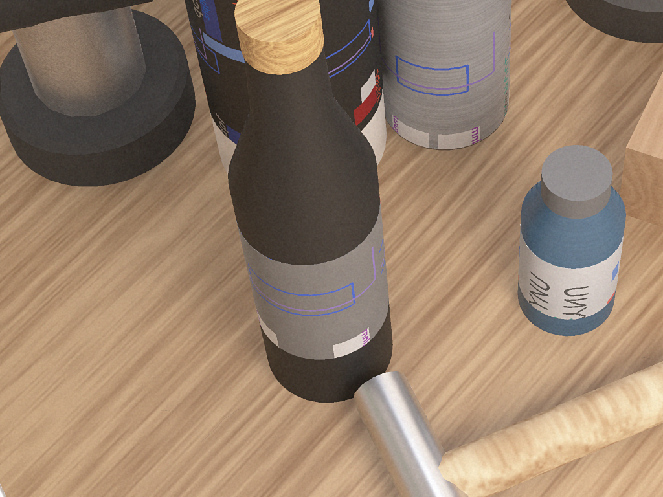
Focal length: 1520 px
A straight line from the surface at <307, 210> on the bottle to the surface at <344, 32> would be 126 mm long.
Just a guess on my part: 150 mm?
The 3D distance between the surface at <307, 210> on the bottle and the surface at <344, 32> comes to 126 mm.
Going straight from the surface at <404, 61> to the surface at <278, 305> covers 155 mm.
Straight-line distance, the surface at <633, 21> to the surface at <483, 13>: 134 mm.
